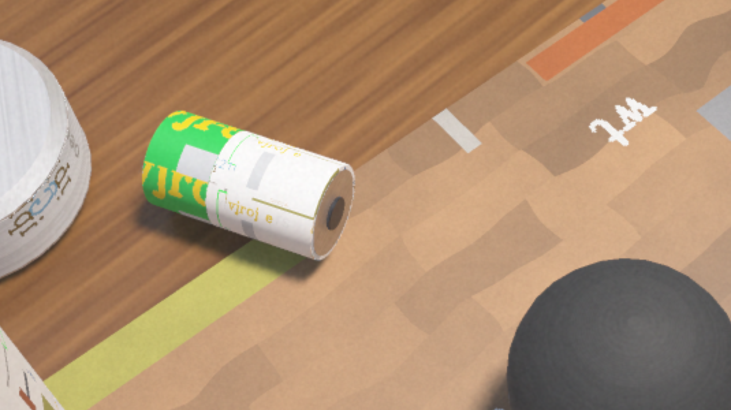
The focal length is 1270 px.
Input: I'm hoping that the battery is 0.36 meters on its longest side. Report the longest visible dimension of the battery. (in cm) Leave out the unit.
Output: 6.7
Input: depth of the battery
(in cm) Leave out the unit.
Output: 40.5
